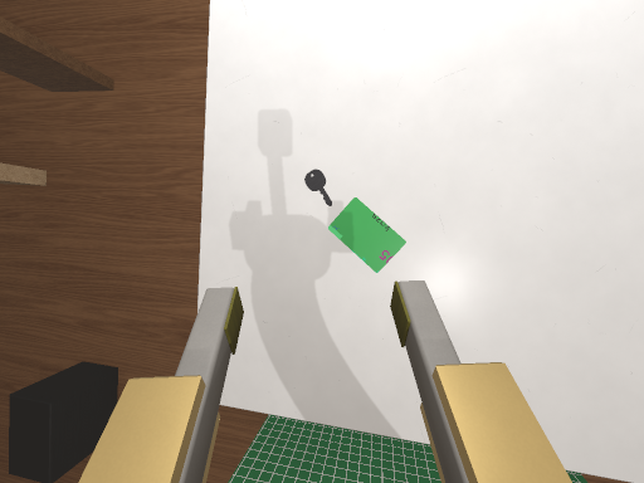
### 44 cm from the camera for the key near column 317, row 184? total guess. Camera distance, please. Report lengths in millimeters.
About 388 mm.

